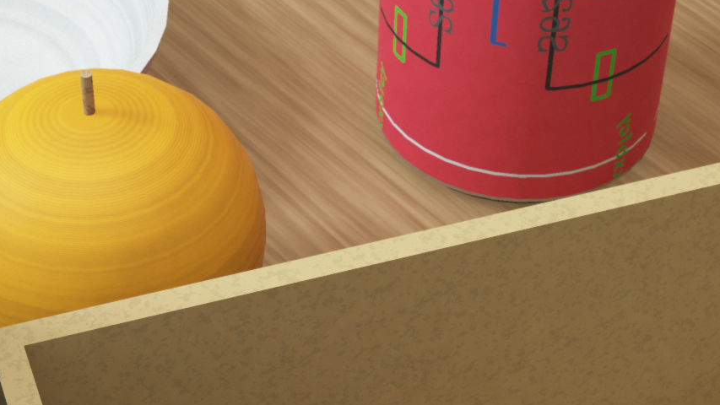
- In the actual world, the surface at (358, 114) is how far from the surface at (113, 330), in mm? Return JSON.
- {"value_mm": 178}
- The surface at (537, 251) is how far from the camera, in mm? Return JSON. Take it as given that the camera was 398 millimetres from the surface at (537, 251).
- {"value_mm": 398}
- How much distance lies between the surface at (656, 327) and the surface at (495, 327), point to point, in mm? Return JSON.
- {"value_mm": 42}
